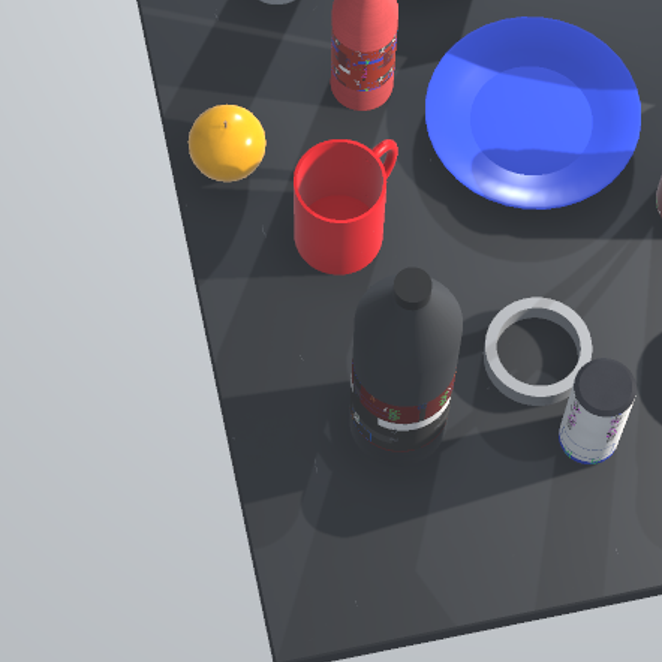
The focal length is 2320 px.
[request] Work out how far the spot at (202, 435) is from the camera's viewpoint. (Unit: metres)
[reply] 3.08 m
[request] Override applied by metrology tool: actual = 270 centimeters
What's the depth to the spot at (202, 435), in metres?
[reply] 2.7 m
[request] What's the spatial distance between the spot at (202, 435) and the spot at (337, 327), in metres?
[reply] 0.86 m
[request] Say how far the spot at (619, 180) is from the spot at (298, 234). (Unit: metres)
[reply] 0.27 m
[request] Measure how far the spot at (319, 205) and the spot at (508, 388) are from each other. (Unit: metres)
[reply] 0.22 m
